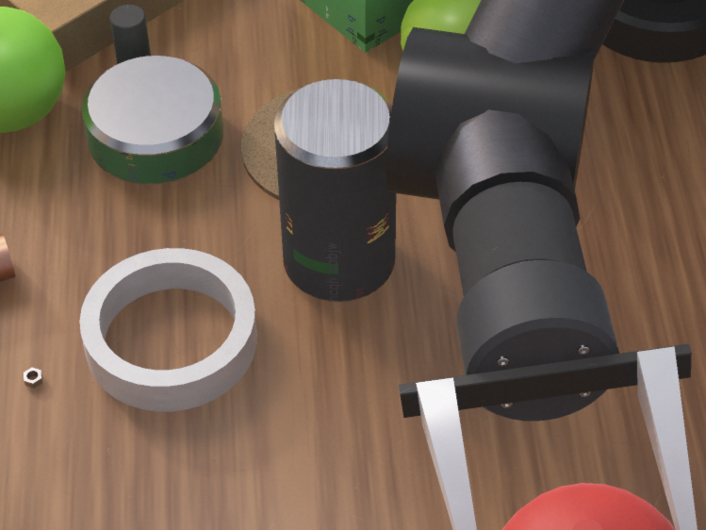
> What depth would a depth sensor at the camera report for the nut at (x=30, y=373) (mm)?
955
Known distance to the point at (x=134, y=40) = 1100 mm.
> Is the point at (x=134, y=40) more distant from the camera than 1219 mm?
No.
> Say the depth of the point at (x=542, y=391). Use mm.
735
